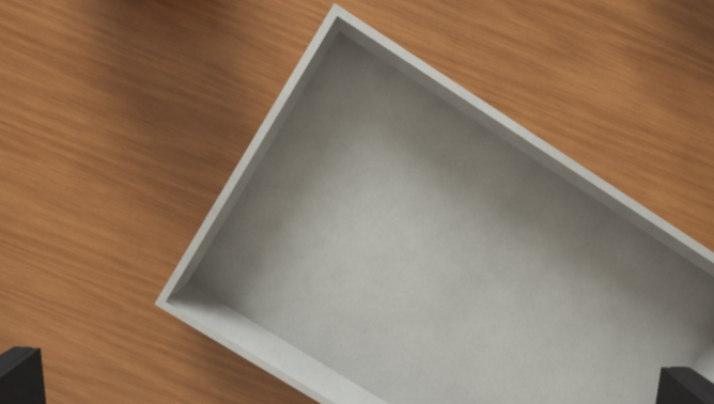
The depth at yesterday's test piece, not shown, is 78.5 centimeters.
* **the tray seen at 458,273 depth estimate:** 19.2 centimeters.
